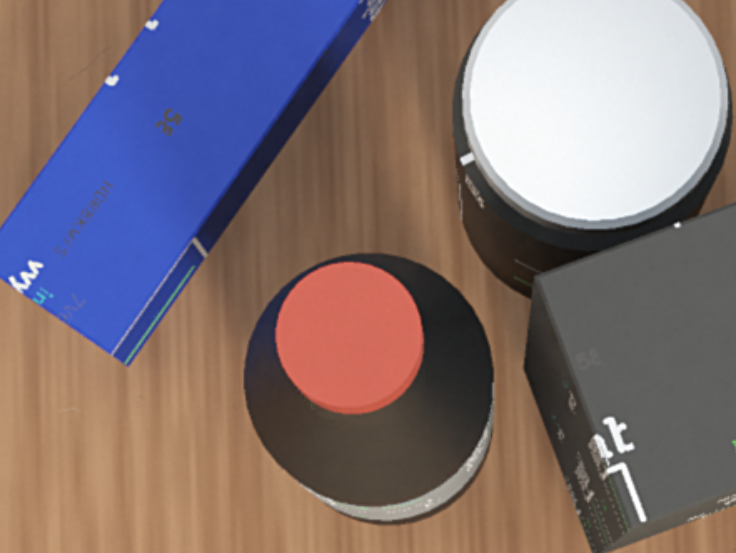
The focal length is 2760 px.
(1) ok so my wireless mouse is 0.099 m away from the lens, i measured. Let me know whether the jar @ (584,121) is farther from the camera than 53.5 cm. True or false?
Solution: true
